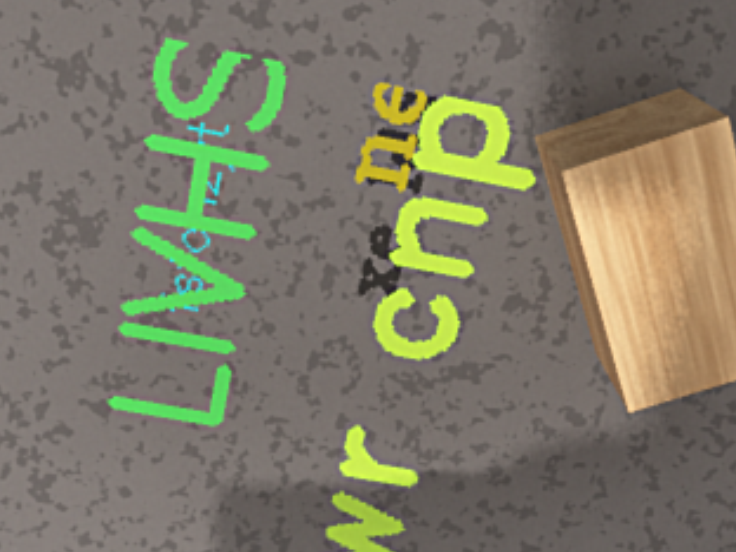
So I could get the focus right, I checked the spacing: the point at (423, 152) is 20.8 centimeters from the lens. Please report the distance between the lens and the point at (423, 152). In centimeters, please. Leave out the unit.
20.8

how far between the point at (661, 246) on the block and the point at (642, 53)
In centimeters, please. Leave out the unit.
4.1

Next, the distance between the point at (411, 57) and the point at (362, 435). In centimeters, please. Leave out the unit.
8.4

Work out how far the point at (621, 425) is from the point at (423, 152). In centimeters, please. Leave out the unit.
7.8

